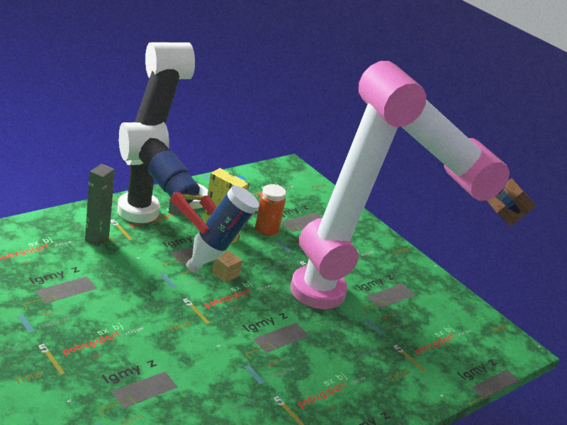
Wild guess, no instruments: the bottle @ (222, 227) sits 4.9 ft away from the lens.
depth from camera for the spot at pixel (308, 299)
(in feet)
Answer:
6.6 ft
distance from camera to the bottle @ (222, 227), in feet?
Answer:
5.5 ft
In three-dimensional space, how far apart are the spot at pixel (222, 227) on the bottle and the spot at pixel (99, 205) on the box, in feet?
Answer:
1.5 ft
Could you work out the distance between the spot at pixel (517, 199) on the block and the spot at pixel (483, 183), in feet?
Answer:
0.9 ft
